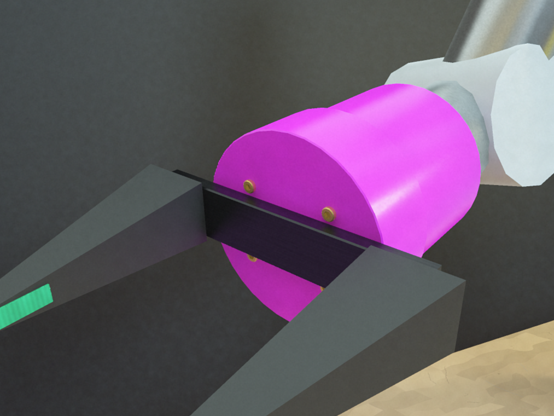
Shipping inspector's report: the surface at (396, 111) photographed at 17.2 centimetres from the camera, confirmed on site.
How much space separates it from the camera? 17.2 centimetres
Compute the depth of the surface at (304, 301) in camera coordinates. 16.8 centimetres
